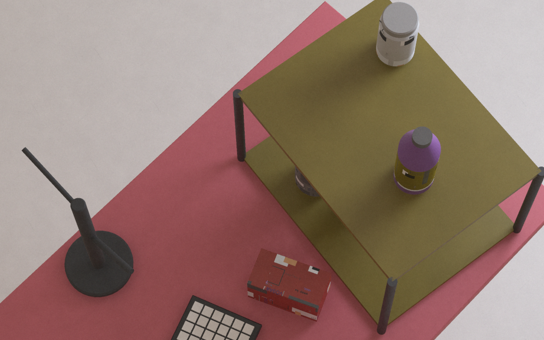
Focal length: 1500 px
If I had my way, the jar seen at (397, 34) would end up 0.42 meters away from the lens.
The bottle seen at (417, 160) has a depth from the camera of 2.24 meters.
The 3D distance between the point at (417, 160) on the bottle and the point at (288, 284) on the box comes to 0.38 meters.
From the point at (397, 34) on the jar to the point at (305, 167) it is 0.25 meters.
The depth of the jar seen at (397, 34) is 2.33 meters.
